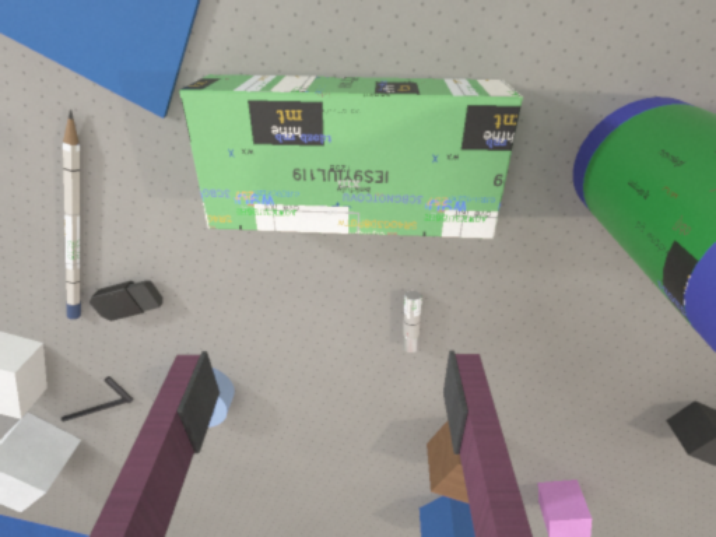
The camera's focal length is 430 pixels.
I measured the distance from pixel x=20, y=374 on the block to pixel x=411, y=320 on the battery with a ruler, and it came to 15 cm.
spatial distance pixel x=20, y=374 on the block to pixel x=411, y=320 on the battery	15 cm.
